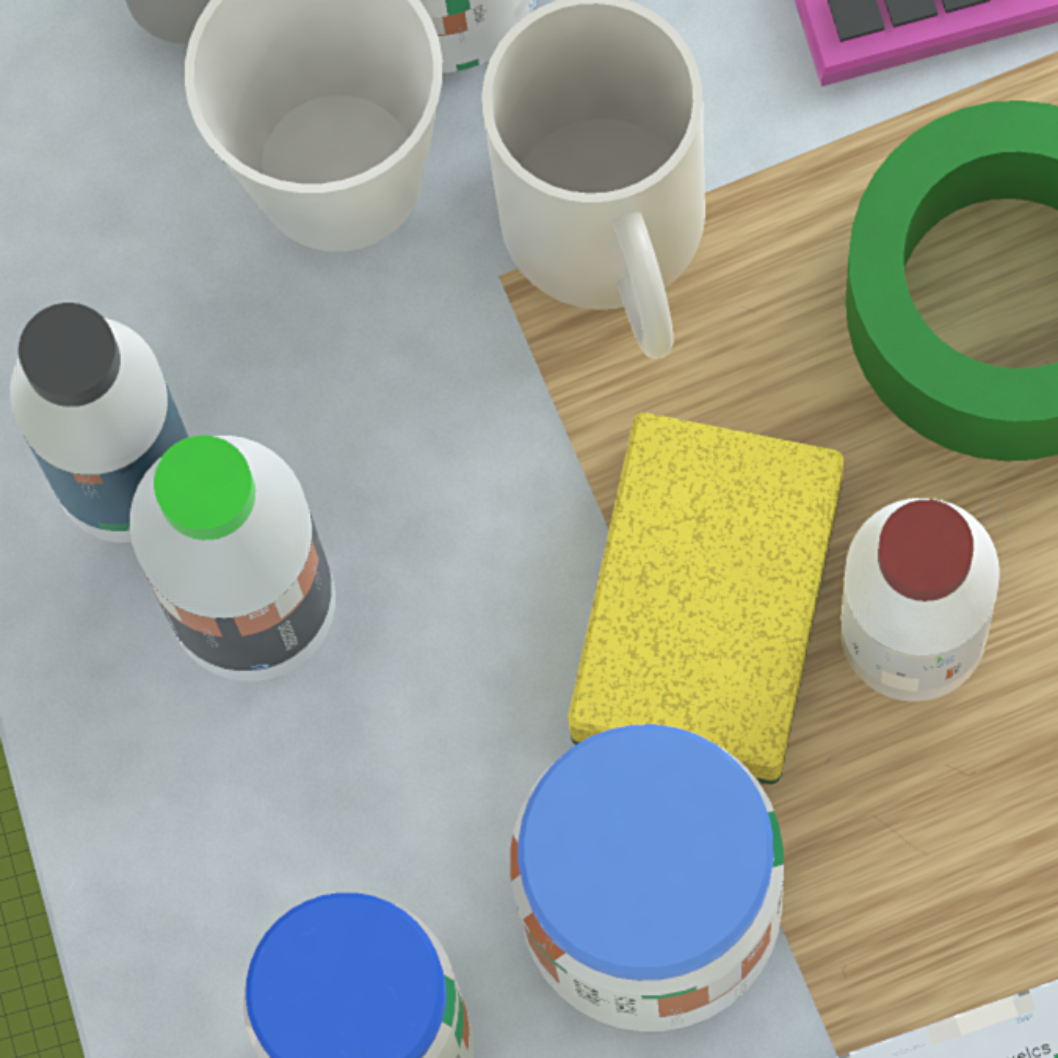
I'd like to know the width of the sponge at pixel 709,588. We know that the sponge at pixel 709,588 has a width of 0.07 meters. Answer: 0.07 meters
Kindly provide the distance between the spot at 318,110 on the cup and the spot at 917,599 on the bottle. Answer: ~0.29 meters
